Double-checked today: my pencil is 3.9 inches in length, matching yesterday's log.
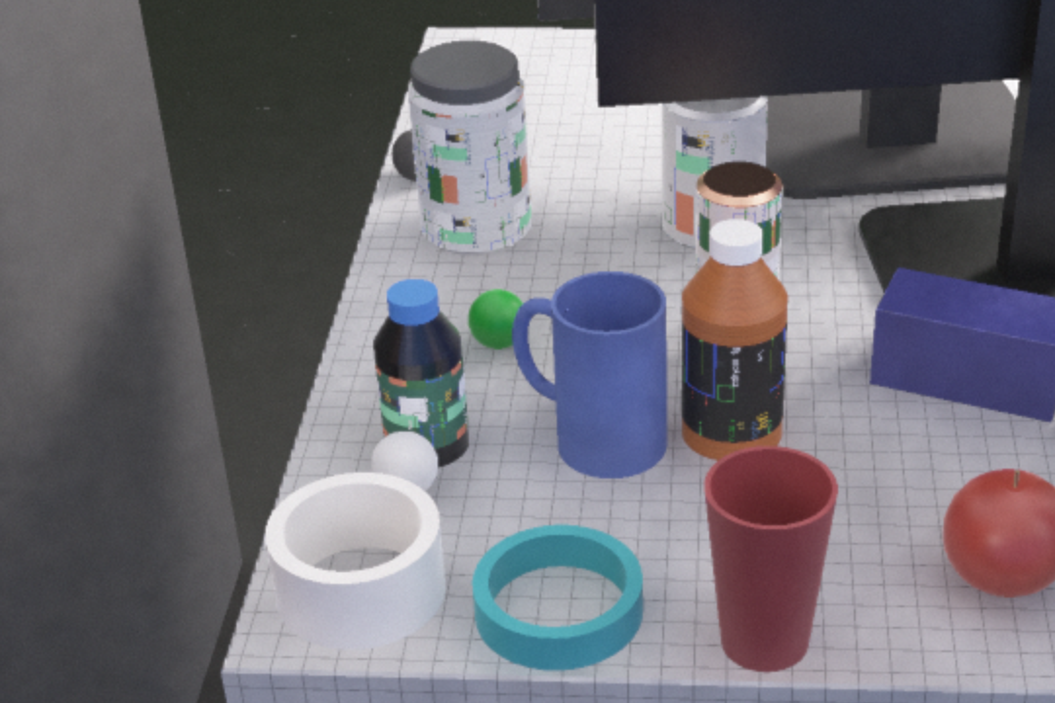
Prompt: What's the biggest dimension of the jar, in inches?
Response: 5.8 inches

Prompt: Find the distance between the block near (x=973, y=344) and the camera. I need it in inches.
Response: 45.8 inches

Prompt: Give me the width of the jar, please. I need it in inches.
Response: 3 inches

